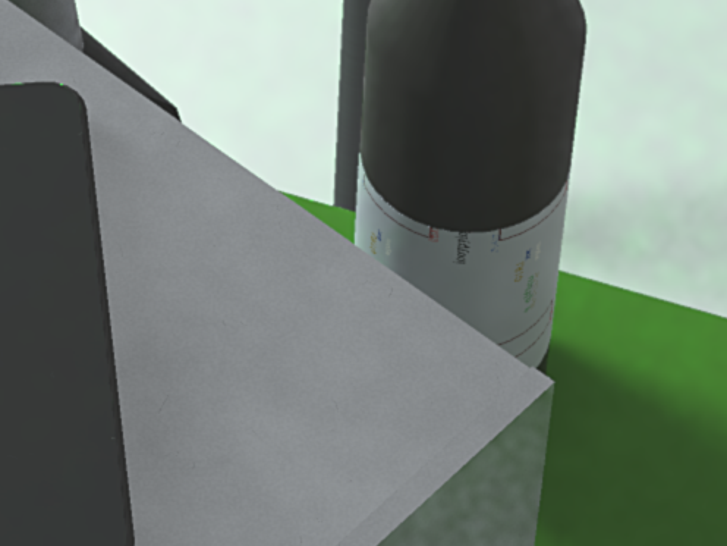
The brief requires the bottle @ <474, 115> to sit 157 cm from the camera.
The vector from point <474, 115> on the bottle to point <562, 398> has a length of 24 cm.
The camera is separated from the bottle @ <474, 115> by 154 cm.
